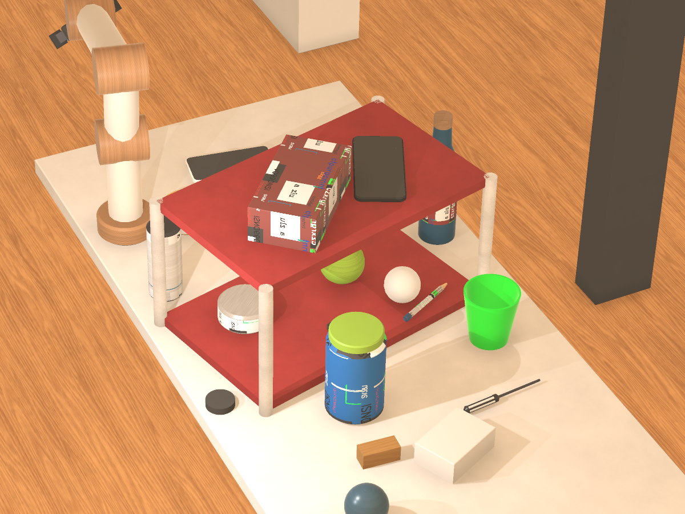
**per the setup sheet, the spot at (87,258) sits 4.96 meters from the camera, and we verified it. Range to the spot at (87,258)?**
4.96 meters

